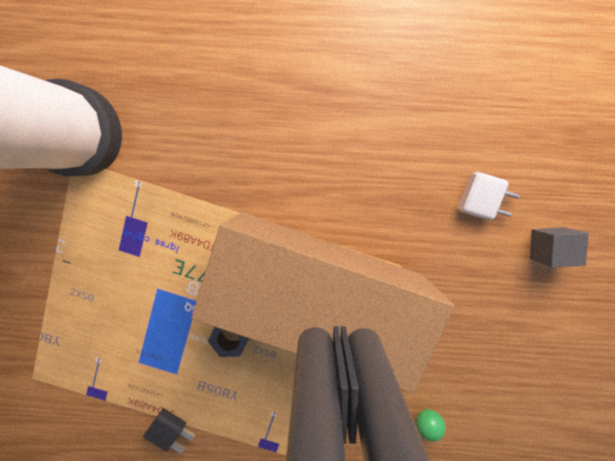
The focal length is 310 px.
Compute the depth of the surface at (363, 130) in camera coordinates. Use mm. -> I'd say 313 mm.
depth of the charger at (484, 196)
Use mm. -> That's 305 mm.
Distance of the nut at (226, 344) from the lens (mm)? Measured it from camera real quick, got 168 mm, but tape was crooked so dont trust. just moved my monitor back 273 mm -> It's roughly 345 mm from the lens.
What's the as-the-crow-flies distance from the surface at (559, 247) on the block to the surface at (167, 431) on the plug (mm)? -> ~453 mm
